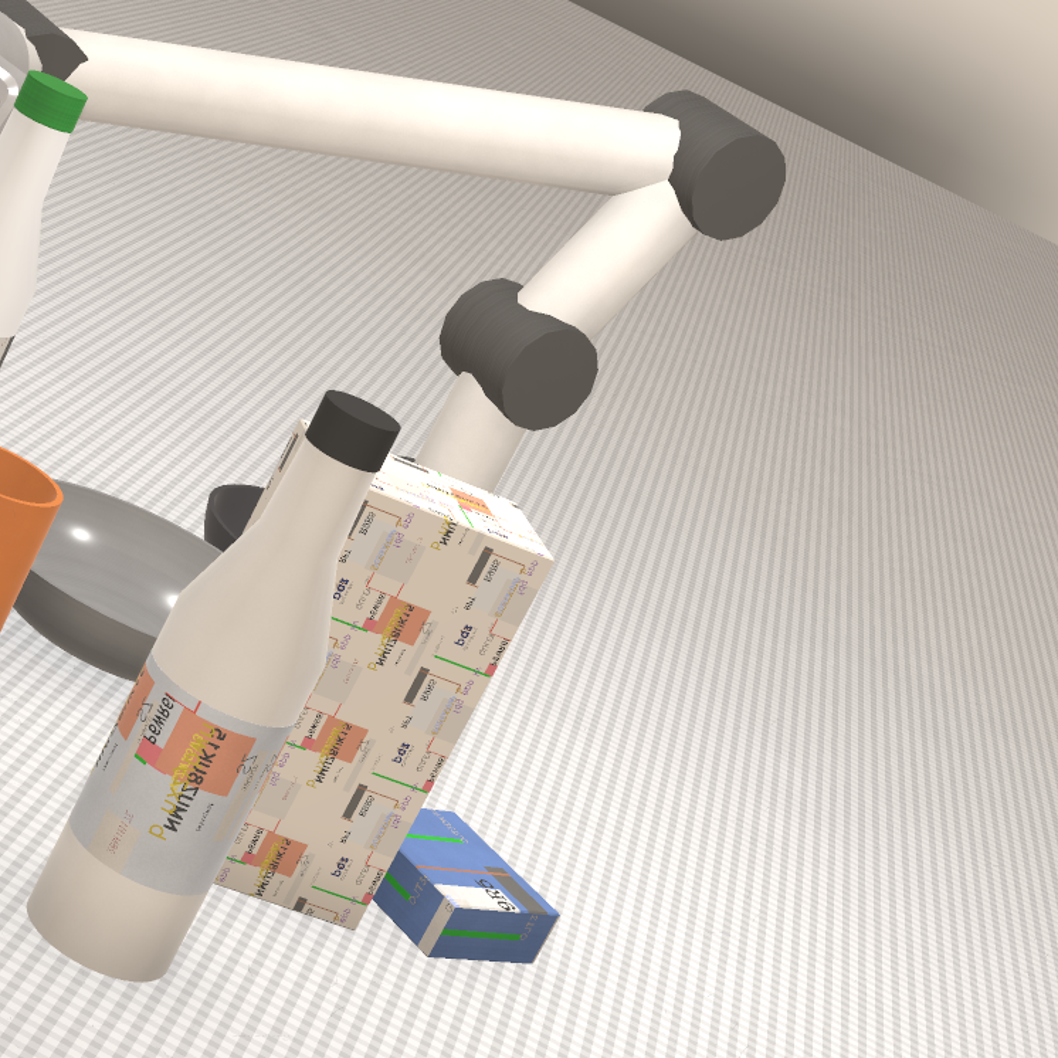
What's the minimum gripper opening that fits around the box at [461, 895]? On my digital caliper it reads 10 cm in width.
10 cm
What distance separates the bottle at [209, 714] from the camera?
The camera is 138 cm from the bottle at [209, 714].
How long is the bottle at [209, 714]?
32 cm.
